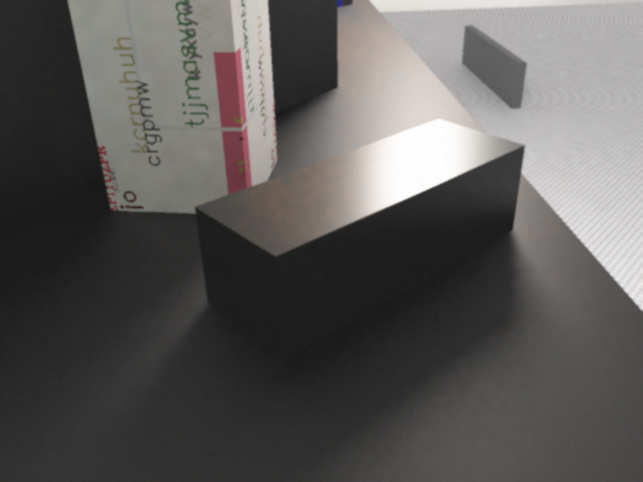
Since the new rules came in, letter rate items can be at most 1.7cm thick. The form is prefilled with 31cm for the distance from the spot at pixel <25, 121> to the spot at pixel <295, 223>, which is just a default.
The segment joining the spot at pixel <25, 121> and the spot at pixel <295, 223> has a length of 17.9cm.
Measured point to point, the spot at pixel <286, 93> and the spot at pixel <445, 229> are 24.3cm apart.
